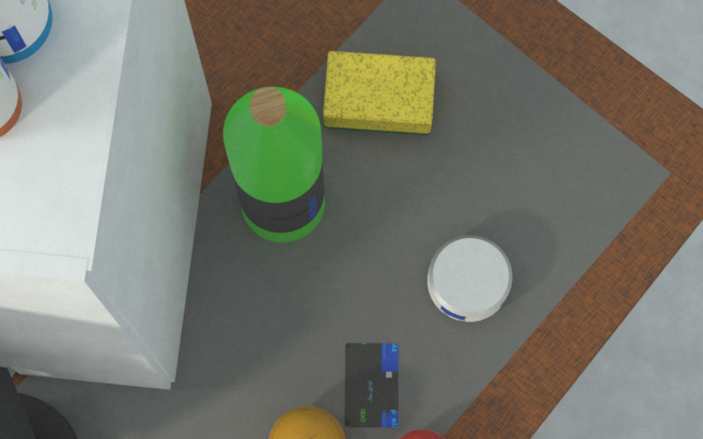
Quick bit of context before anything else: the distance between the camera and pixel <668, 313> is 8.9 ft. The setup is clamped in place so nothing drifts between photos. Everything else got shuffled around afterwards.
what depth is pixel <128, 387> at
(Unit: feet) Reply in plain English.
The camera is 6.2 ft from pixel <128, 387>.
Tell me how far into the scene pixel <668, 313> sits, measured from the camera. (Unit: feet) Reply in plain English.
That's 8.9 ft.
